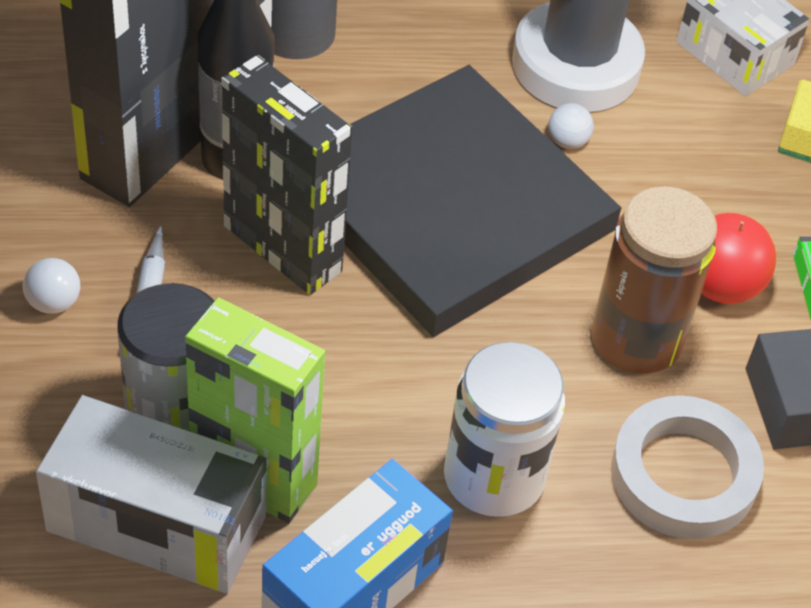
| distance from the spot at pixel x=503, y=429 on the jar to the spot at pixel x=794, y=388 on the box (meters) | 0.26 |
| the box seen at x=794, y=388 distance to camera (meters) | 1.35 |
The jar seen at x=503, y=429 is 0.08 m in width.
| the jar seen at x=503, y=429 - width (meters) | 0.08 |
